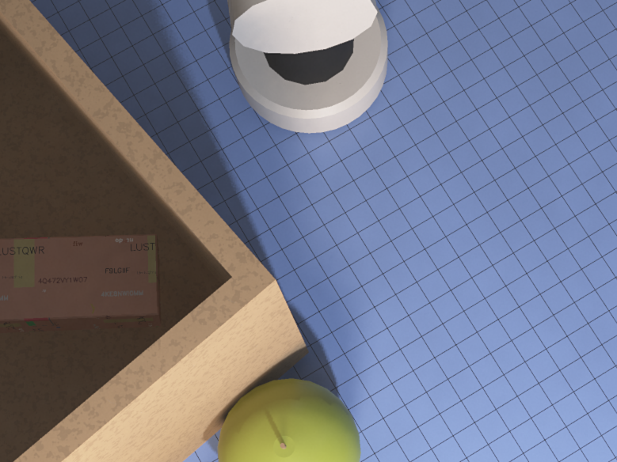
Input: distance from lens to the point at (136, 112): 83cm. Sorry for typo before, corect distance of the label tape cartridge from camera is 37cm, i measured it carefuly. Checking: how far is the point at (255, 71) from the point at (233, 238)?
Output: 26.5cm.
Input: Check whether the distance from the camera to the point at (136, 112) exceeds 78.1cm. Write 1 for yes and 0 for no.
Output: 1
